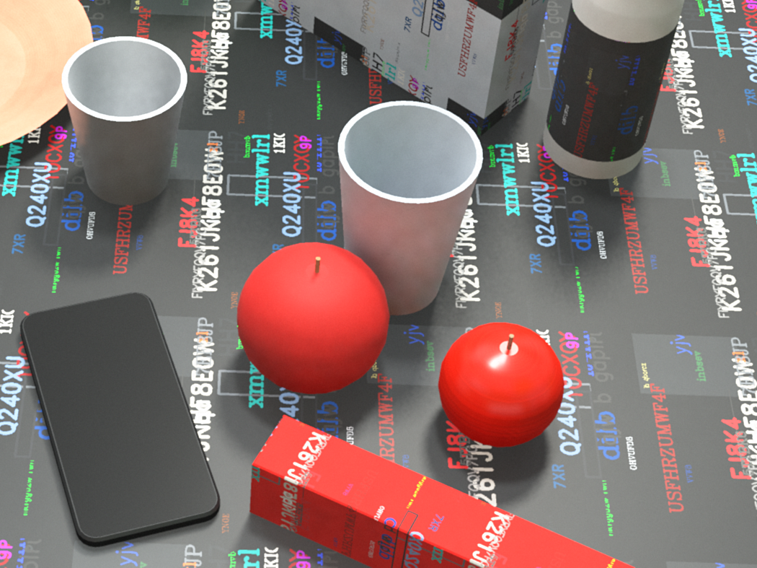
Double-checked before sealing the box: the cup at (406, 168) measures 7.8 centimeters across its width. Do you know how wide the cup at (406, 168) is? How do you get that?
True size ~ 7.8 cm, as given
Answer: 7.8 cm
